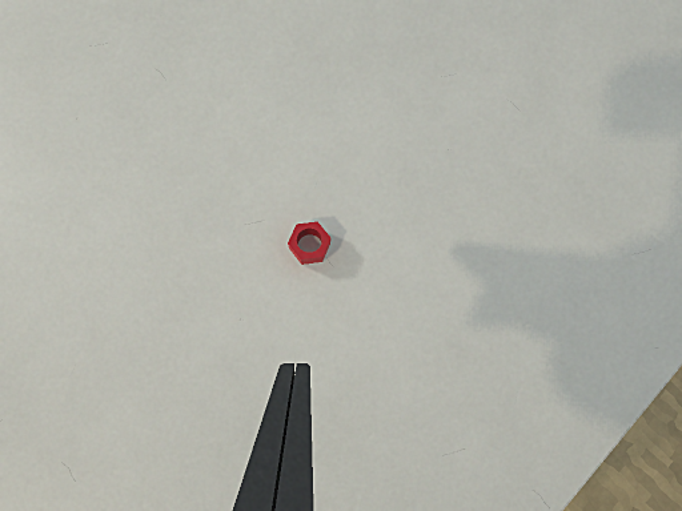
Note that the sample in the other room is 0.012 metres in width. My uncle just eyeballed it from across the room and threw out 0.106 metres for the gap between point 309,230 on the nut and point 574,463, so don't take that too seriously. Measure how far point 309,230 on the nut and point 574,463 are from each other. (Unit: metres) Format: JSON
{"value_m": 0.17}
